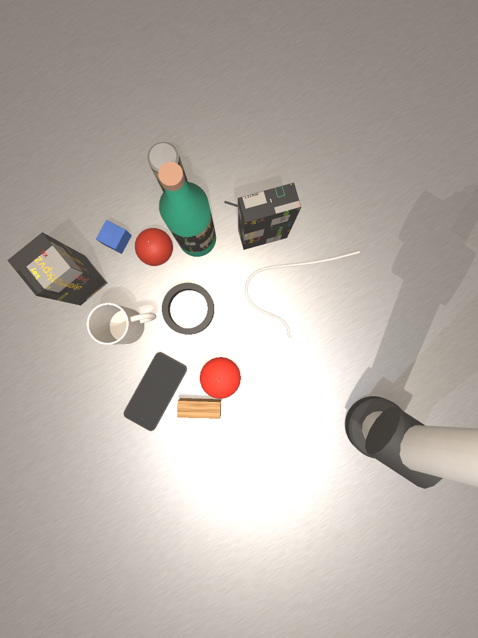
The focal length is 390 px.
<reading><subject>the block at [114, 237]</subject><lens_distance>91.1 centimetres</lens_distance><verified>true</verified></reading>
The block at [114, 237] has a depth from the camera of 91.1 centimetres.
